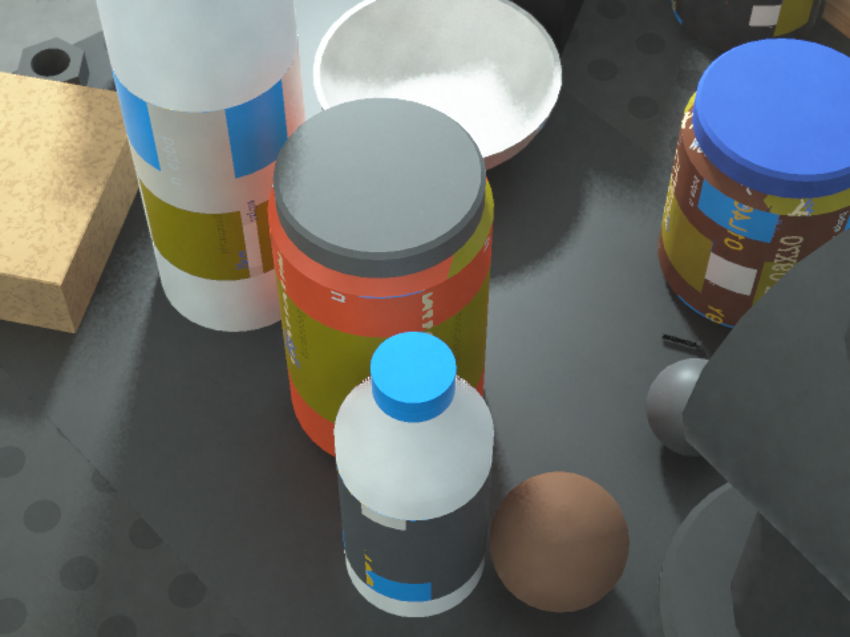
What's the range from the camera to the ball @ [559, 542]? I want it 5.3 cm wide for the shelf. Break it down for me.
Real size: about 5.5 cm
Opposite edges: (497, 573), (621, 511)
Size in pixels = sqrt((621 - 497)^2 + (573 - 511)^2) = 139 px
Focal length: about 1550 px
Depth = focal length * real size / size in pixels = 1550 * 5.5 / 139 = 61.3 cm
